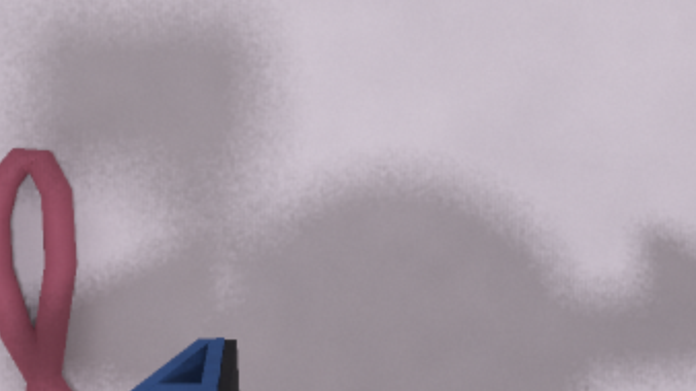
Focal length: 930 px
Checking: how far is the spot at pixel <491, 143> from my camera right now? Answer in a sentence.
The distance between the lens and the spot at pixel <491, 143> is 8.8 inches.
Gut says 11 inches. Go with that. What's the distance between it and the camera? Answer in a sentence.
Along the camera's viewing axis, the spot at pixel <491, 143> is 8.8 inches out.
